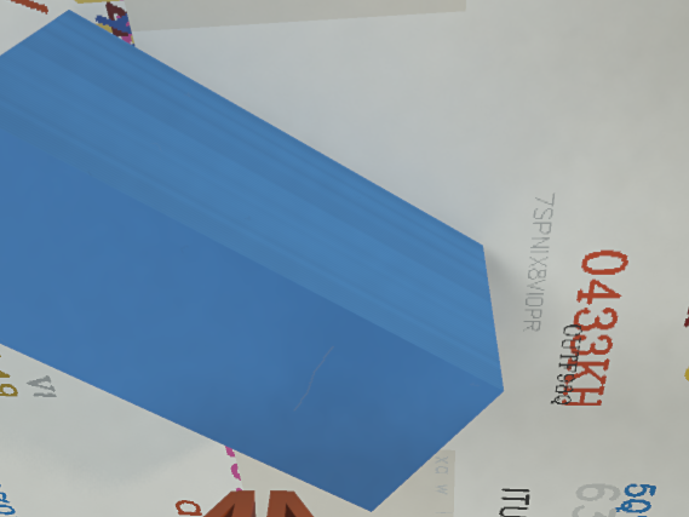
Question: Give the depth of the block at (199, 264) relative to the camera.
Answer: 0.104 m

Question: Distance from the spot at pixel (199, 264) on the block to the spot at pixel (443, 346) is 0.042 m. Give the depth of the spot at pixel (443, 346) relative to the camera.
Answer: 0.115 m

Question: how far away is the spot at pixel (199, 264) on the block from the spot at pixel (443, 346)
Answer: 0.042 m

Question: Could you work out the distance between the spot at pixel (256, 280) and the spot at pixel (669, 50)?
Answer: 0.084 m

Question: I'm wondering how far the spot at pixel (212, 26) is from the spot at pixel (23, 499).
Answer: 0.171 m

